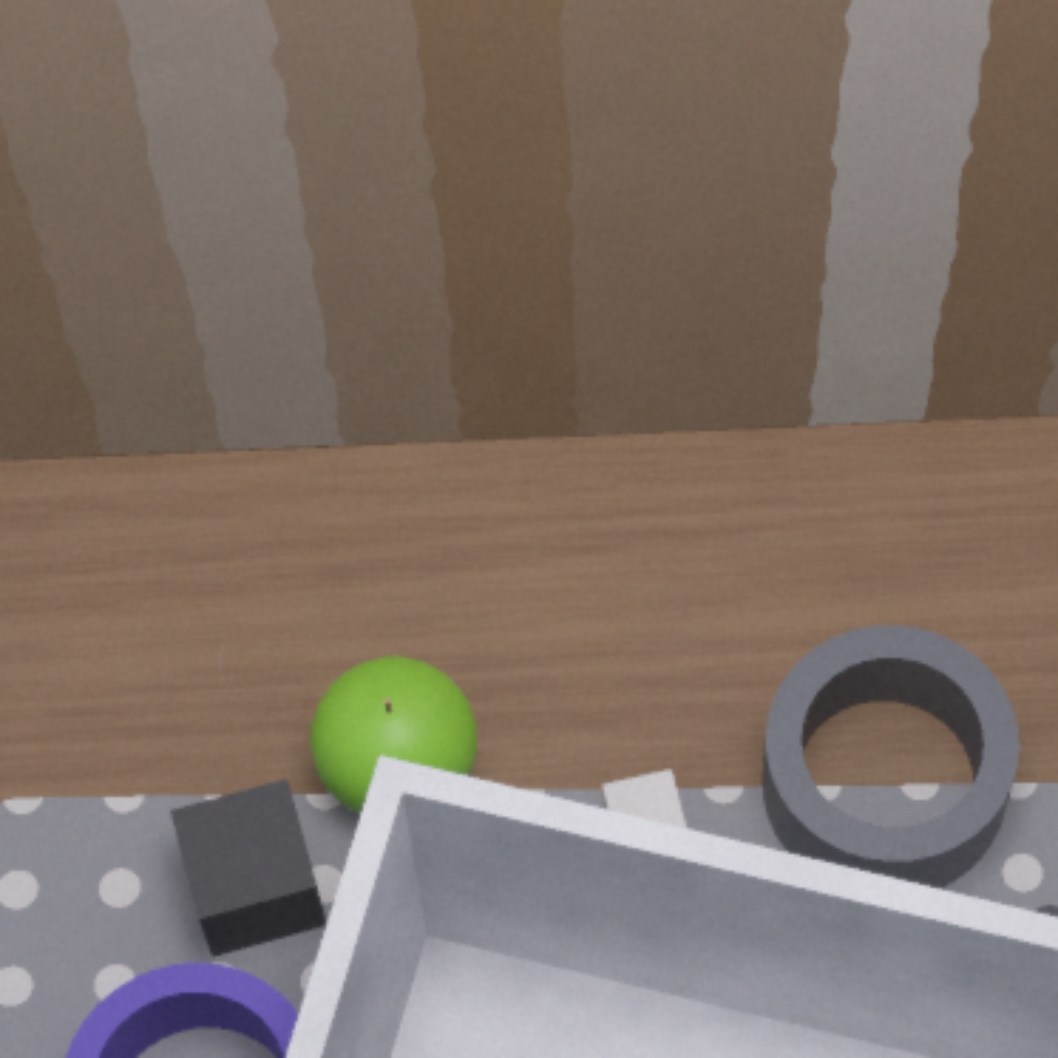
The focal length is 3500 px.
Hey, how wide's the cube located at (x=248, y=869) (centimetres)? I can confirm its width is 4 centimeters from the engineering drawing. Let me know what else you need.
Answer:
4 cm
